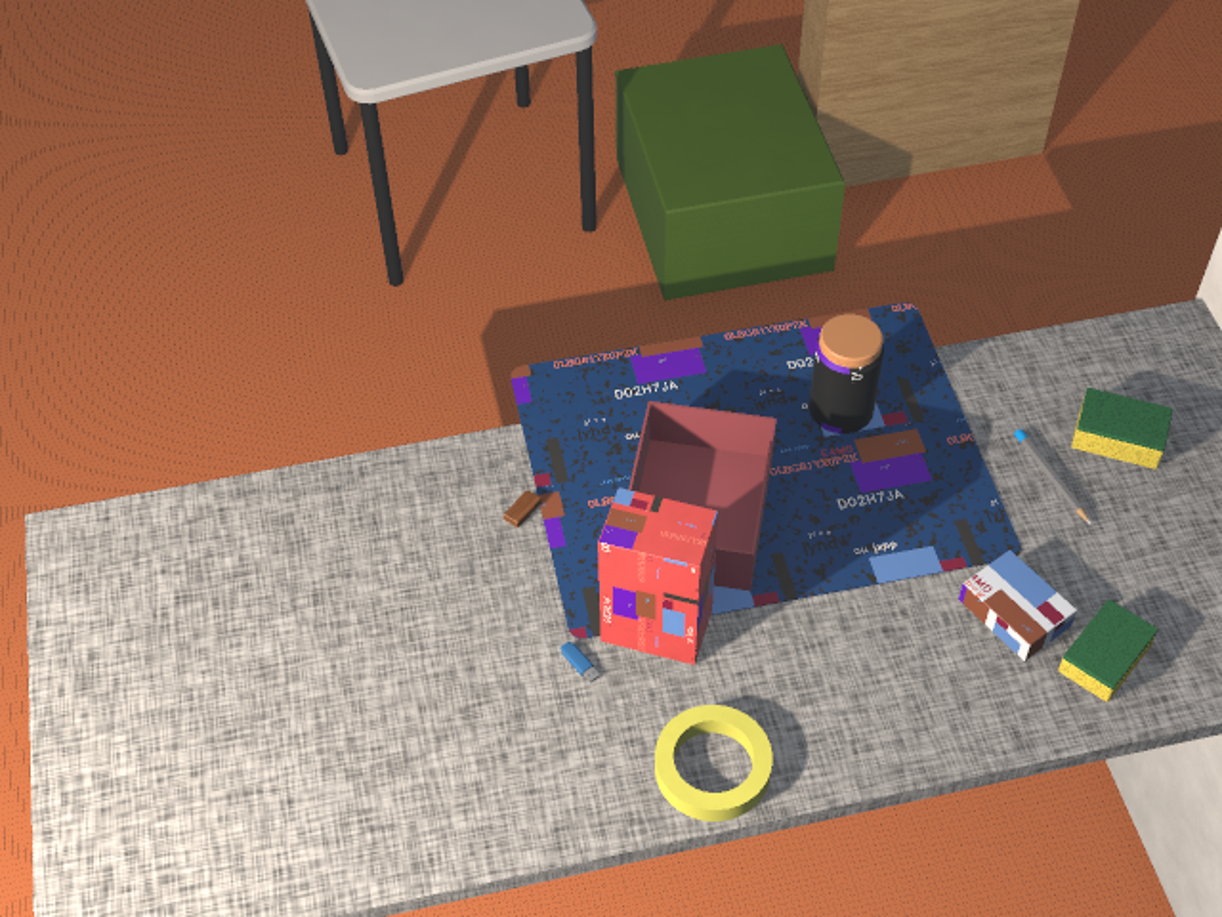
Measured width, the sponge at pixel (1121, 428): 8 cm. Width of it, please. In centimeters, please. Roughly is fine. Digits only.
8
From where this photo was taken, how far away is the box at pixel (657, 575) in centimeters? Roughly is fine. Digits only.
141
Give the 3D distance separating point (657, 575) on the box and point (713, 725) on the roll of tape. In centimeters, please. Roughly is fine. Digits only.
14
